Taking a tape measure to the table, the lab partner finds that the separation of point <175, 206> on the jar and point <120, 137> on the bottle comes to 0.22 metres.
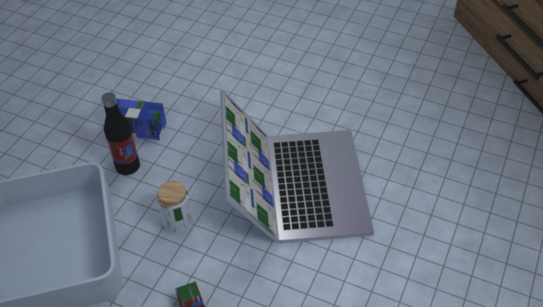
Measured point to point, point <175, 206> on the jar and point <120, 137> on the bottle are 0.22 metres apart.
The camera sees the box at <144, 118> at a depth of 1.59 metres.
